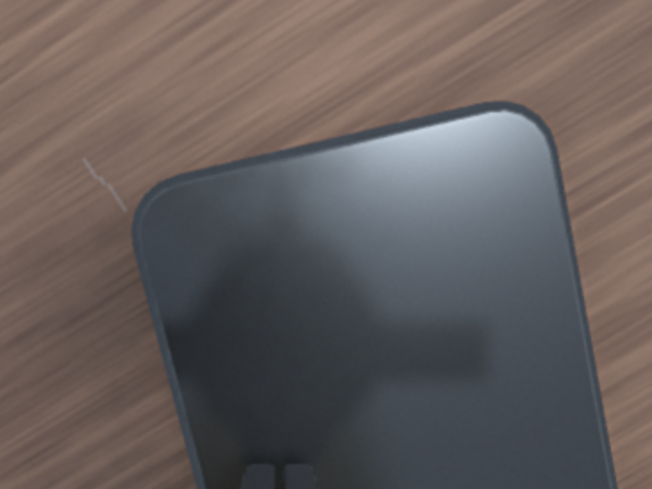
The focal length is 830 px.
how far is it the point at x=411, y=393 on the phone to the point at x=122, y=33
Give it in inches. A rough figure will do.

Just about 3 in.

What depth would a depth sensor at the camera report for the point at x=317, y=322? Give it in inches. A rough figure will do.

6 in from the camera.

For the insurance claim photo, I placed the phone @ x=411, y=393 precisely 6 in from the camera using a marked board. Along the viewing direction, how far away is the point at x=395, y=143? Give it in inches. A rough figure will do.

It's 6 in away.

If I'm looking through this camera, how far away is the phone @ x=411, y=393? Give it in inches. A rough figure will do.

I'll go with the given 6 in.

